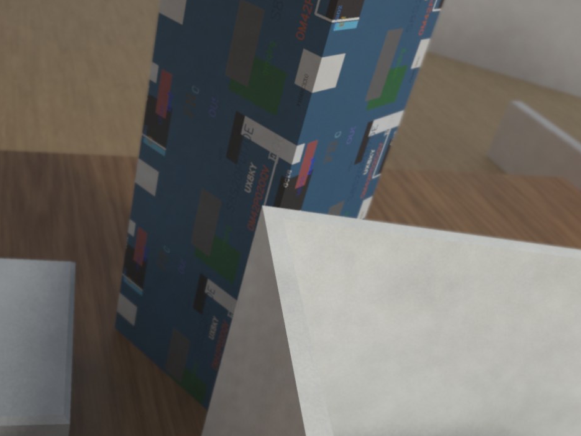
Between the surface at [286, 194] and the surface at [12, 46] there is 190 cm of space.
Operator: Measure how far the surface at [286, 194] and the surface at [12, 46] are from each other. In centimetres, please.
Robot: 190 cm
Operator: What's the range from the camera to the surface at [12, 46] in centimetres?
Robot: Roughly 185.3 cm
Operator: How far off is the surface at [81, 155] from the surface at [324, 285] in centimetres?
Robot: Roughly 24.5 cm
